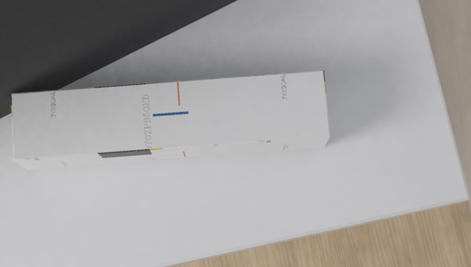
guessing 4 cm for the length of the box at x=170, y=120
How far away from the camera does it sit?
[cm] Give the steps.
Real size ≈ 19.5 cm
Opposite edges: (12, 132), (327, 108)
Size in the image = √((327 - 12)² + (132 - 108)²) = 316 px
Focal length ≈ 950 px
Distance = focal length · real size / size in the image = 950 · 19.5 / 316 = 58.6 cm
